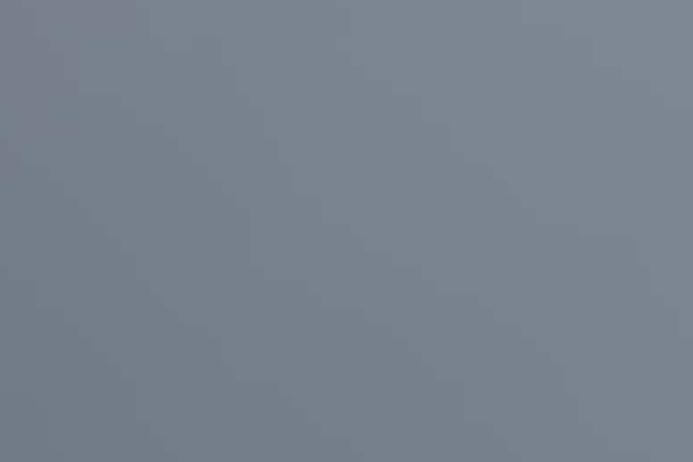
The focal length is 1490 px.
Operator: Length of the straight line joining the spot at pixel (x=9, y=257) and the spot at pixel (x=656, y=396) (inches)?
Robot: 6.8 inches
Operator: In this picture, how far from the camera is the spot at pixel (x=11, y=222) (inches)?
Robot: 13.3 inches
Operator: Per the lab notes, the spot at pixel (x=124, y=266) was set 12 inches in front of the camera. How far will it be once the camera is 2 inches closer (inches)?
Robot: 10 inches
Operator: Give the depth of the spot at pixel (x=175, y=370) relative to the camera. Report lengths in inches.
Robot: 11.7 inches
